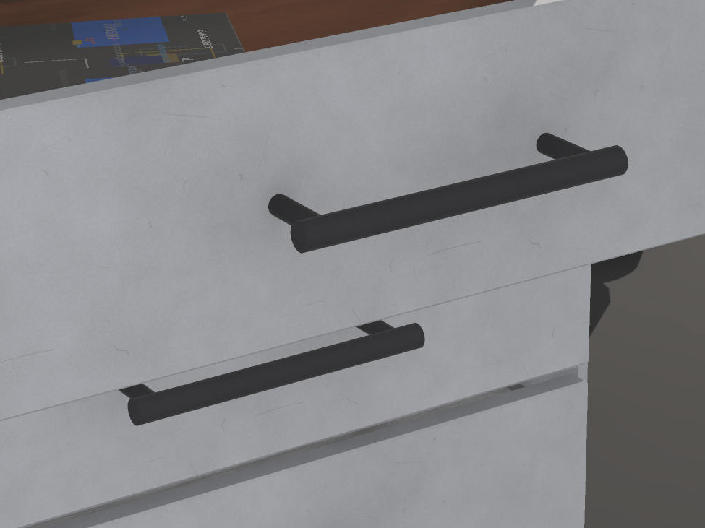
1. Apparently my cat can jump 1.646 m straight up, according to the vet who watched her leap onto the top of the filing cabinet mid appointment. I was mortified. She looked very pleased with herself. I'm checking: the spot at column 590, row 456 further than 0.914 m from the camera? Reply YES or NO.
YES
